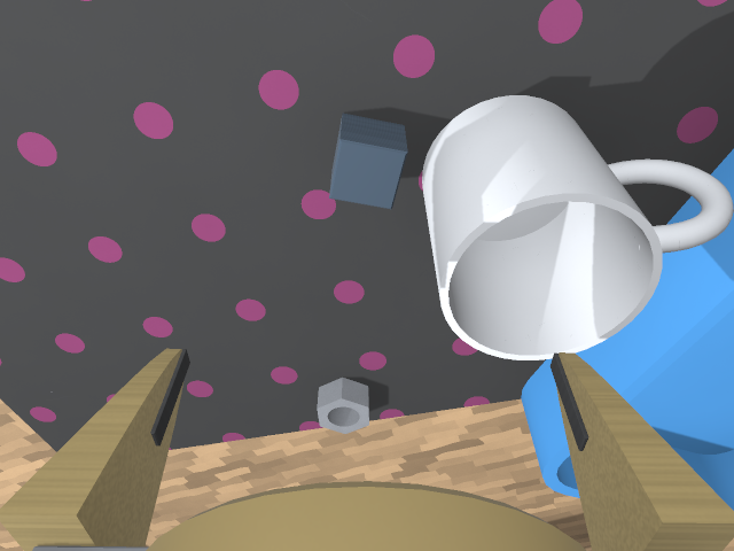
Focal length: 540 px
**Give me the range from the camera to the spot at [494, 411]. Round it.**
roughly 0.37 m

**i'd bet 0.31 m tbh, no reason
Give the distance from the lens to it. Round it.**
roughly 0.37 m

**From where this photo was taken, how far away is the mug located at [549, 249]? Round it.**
roughly 0.25 m

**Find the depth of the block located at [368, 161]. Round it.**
roughly 0.22 m

